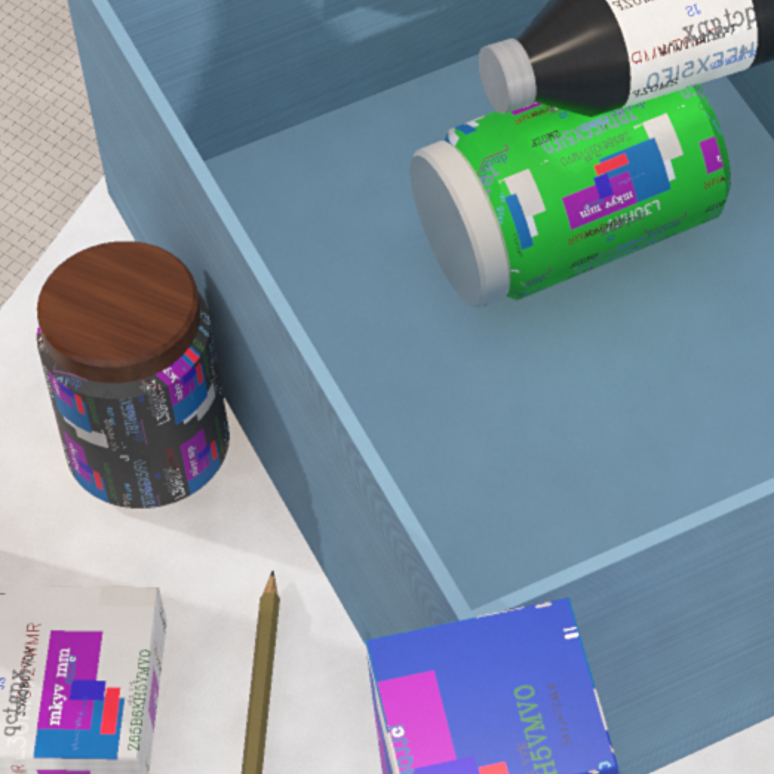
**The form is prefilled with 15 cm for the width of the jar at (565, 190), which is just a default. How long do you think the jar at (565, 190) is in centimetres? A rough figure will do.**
roughly 14 cm

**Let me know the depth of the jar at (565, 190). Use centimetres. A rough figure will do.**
roughly 136 cm

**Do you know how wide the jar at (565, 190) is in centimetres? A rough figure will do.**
roughly 8 cm

